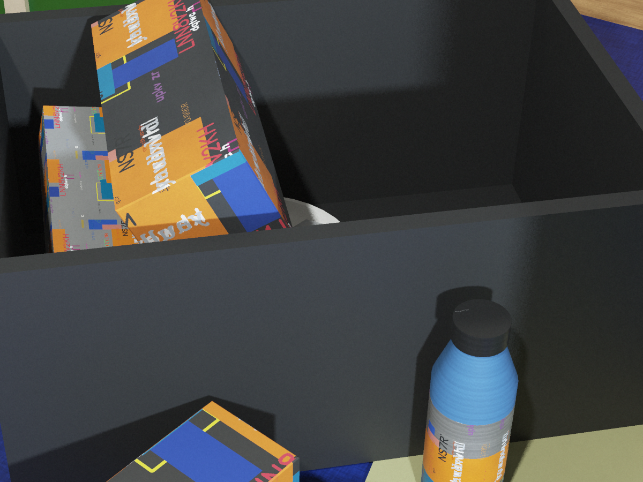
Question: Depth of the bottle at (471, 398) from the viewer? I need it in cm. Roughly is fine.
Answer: 69

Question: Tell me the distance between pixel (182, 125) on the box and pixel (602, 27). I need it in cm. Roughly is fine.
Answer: 60

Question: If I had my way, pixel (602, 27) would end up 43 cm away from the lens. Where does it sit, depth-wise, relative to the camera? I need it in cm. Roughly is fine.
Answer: 120

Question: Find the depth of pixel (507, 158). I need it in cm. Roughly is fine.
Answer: 99

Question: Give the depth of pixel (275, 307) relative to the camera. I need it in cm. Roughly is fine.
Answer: 70

